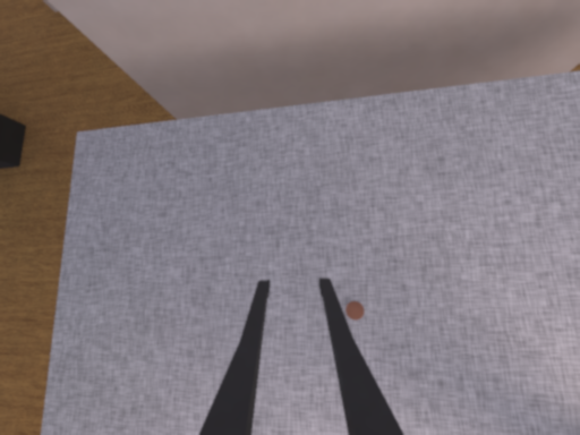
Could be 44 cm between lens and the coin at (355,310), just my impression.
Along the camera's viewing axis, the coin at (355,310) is 36.5 cm out.
